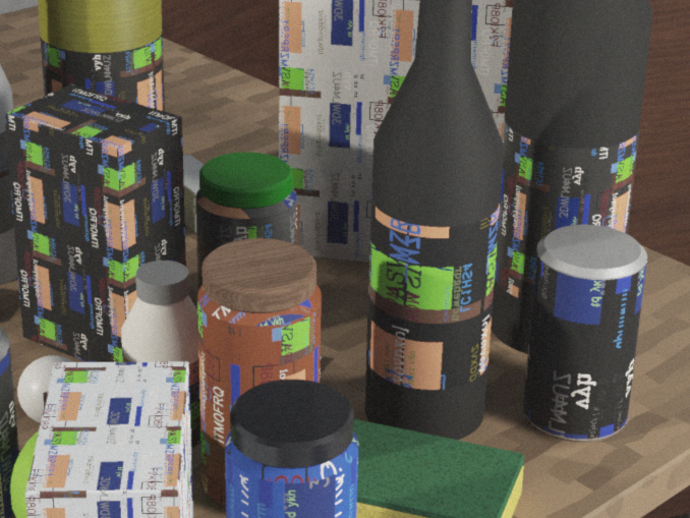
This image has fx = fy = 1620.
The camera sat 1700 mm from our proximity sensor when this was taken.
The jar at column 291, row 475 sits 775 mm from the camera.
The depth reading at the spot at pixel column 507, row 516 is 918 mm.
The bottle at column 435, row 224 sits 929 mm from the camera.
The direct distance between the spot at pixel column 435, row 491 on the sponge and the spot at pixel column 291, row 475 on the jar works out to 157 mm.
